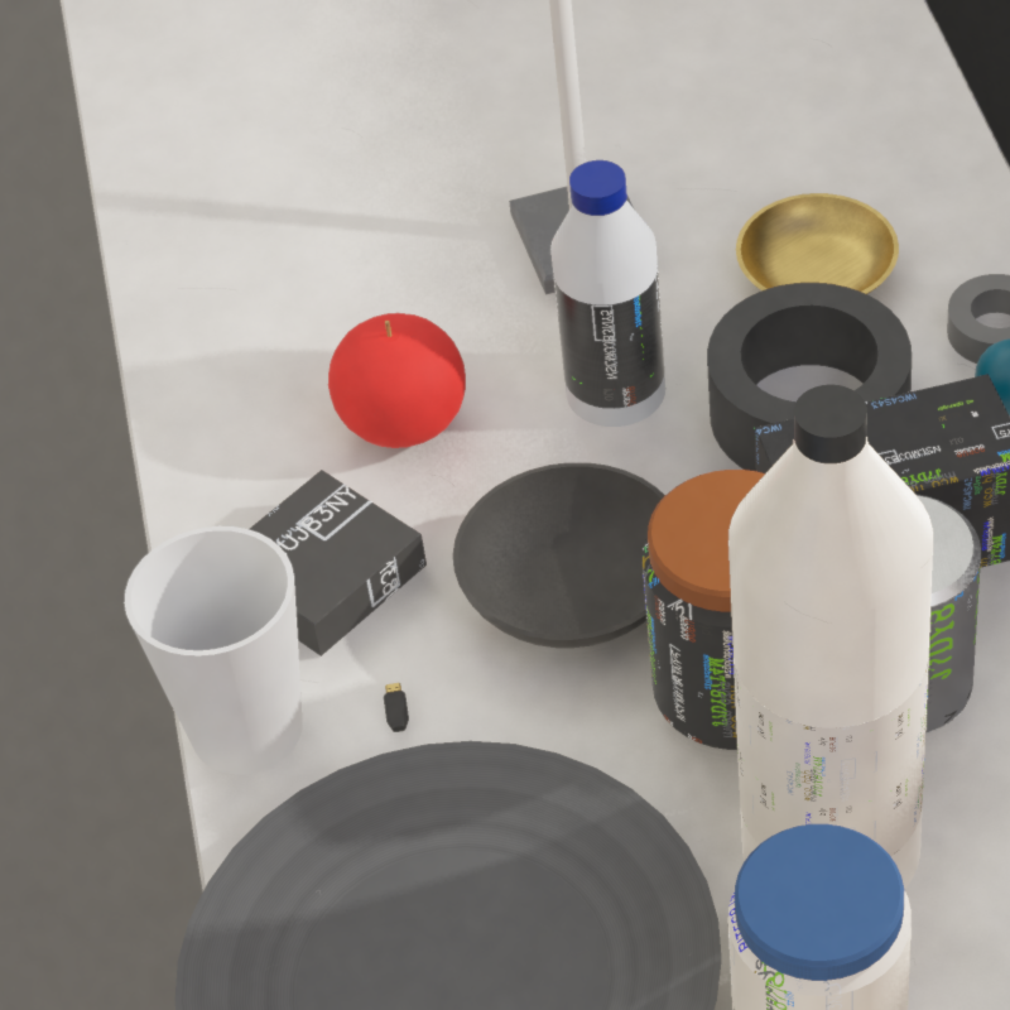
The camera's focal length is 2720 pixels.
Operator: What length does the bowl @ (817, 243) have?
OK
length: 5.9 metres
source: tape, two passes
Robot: That 5.9 metres doesn't fit this picture. I'd estimate 0.095 metres.
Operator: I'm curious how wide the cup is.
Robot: 0.074 metres.
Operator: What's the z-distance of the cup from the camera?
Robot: 1.377 metres.
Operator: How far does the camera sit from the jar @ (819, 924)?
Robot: 1.181 metres.
